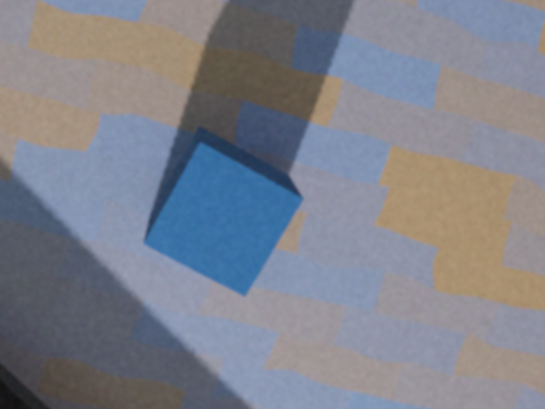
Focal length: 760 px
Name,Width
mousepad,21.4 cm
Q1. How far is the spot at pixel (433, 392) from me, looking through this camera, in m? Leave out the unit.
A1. 0.231

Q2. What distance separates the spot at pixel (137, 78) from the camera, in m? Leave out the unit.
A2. 0.199

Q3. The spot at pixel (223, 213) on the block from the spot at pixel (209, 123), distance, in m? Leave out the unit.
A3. 0.034

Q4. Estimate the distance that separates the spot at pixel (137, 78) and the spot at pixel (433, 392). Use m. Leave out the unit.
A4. 0.131

